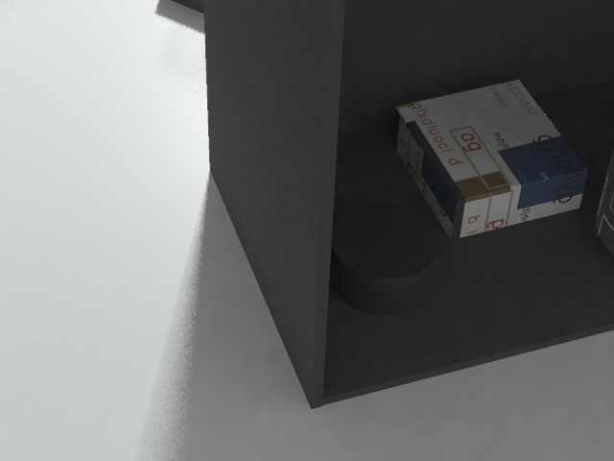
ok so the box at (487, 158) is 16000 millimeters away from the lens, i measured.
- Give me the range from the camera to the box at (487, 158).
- I think there's been a mix-up: it looks like 646 millimeters, not 16000 millimeters.
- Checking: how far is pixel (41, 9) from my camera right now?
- 781 millimeters
